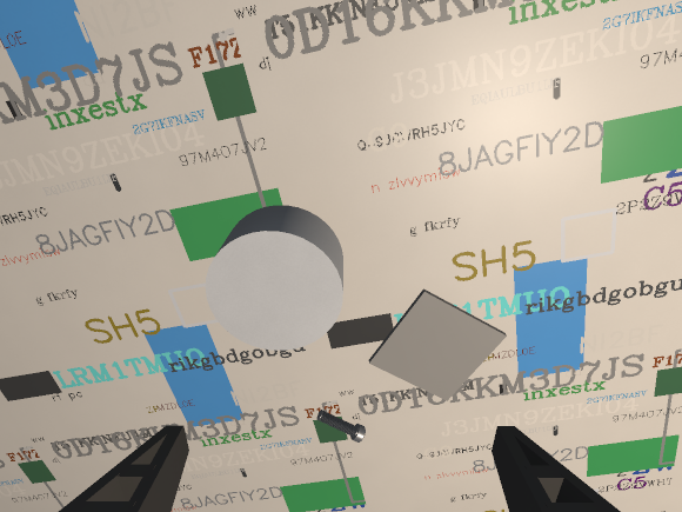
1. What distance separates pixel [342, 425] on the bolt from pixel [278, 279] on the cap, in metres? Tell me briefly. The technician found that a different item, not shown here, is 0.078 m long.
0.111 m or so.
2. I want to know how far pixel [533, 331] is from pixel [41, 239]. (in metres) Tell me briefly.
The distance is about 0.242 m.
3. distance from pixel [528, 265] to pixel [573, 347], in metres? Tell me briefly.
I'd say 0.057 m.
